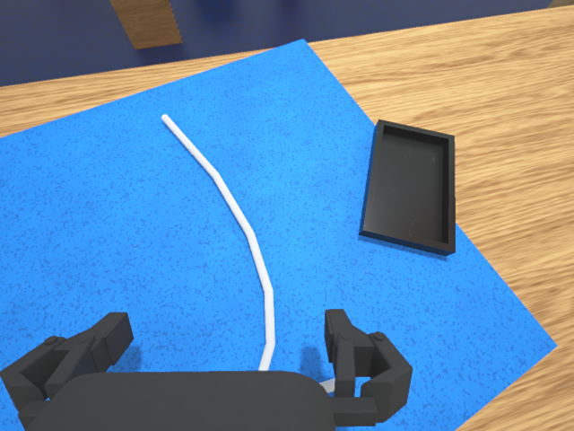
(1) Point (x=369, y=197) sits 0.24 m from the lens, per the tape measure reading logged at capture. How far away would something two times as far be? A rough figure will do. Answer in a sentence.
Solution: It works out to 0.48 m.
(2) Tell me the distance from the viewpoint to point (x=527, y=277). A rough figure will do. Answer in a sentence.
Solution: The range from the camera to point (x=527, y=277) is 0.23 m.
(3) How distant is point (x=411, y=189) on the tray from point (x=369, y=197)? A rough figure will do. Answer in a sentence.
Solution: Measured point to point, point (x=411, y=189) on the tray and point (x=369, y=197) are 0.05 m apart.
